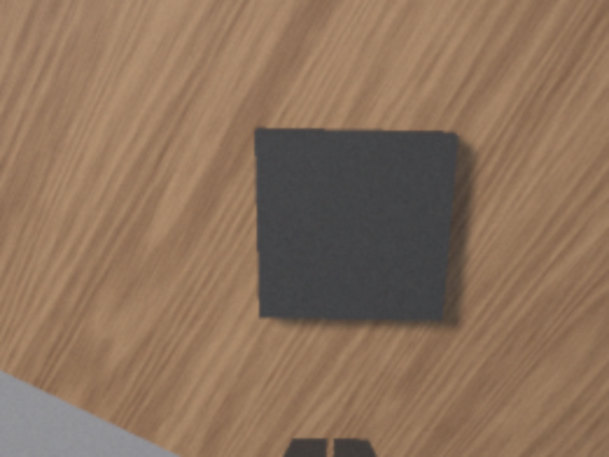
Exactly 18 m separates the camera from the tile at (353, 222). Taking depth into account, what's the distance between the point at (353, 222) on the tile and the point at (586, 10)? 7.8 centimetres
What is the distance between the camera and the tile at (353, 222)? Roughly 18.5 centimetres. The 18 m figure must have the wrong number or unit.
